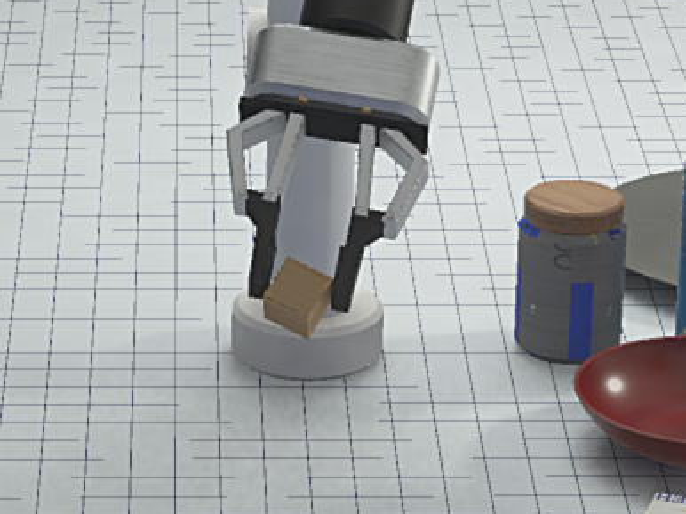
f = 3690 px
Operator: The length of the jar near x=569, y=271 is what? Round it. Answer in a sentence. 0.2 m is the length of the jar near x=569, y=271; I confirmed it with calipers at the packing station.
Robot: The span of the jar near x=569, y=271 along its longest direction is 0.2 m.
